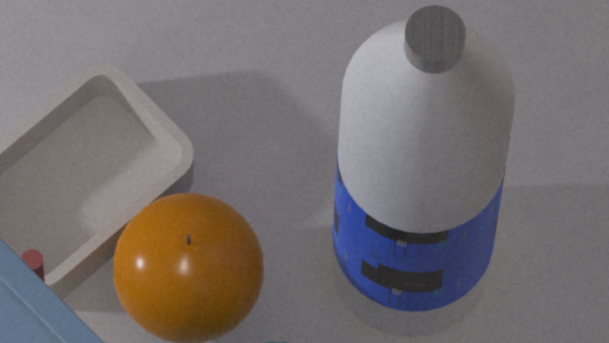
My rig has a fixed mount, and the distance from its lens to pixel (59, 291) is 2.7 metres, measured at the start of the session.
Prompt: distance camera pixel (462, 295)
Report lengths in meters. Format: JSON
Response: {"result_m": 2.67}

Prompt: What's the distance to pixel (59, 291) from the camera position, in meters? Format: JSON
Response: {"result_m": 2.7}

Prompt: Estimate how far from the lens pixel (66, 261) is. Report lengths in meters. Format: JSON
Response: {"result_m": 2.69}

